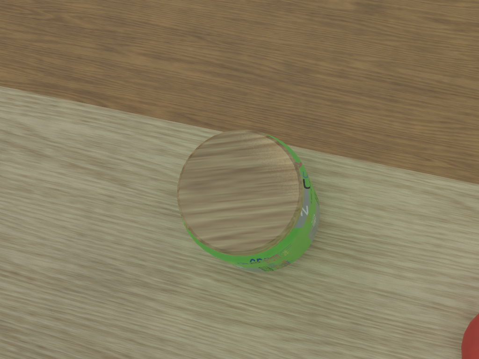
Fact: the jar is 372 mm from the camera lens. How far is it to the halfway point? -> It works out to 186 mm.
